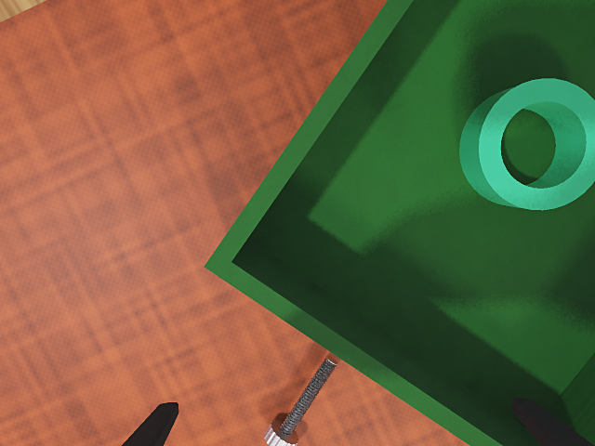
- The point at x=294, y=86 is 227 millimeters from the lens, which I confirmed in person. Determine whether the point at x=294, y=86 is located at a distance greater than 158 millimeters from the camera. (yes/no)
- yes
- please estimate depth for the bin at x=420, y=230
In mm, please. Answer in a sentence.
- The depth is 233 millimeters.
